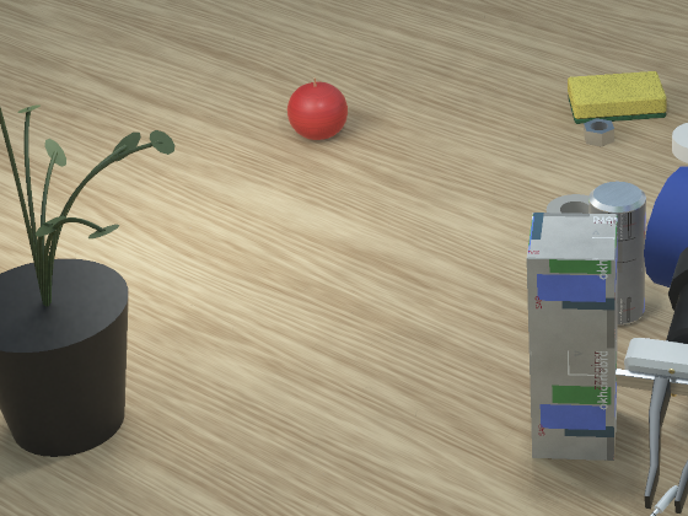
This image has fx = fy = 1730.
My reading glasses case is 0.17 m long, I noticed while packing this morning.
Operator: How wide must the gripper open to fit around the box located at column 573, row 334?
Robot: Approximately 0.07 m.
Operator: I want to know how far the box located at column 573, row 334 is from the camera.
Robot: Approximately 1.42 m.
